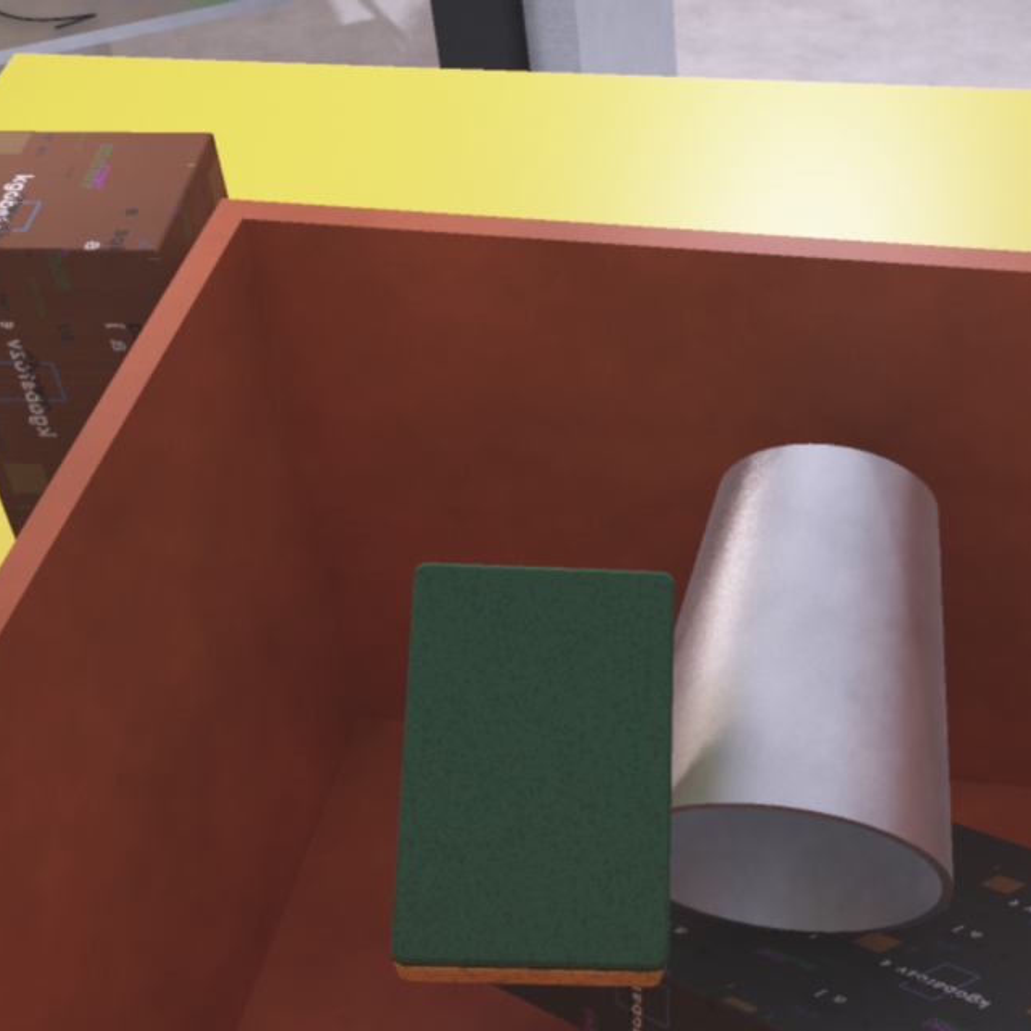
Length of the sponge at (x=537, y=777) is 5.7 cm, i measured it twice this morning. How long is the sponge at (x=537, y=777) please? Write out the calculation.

Physical size: about 5.7 cm (from the question)
Answer: 5.7 cm
